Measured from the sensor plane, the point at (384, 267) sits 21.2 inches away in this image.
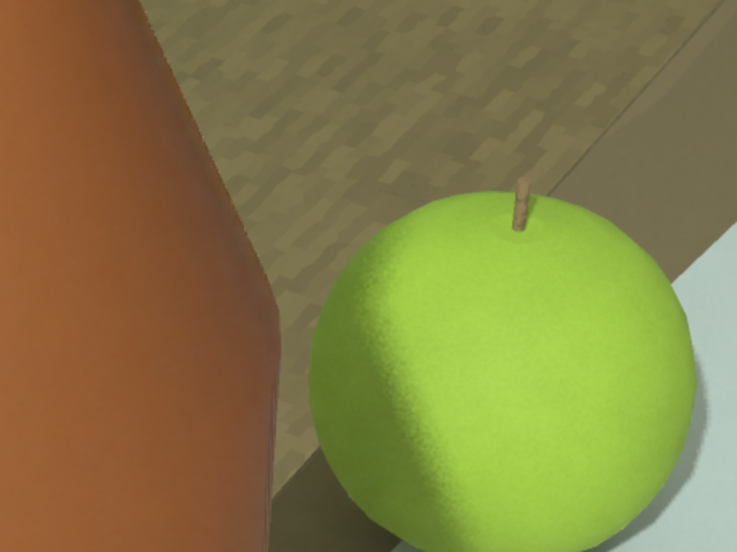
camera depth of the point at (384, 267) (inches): 21.2
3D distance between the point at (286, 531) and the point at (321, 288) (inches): 50.8
